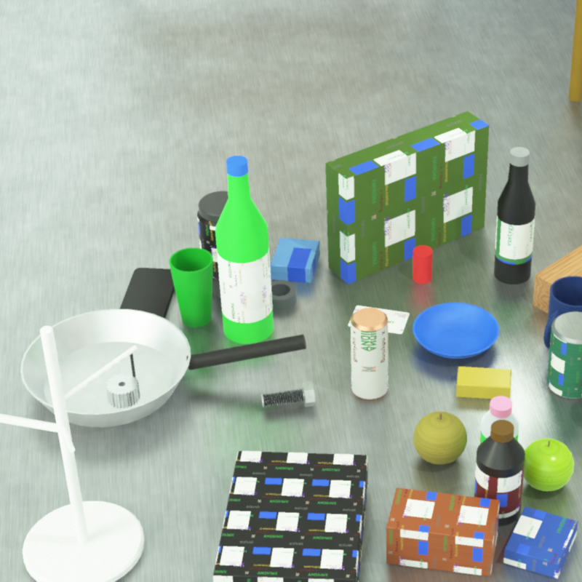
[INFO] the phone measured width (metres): 0.07
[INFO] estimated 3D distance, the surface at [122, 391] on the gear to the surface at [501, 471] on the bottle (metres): 0.49
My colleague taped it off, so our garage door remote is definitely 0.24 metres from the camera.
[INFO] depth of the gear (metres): 1.82
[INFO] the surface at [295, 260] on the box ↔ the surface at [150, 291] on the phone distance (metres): 0.23
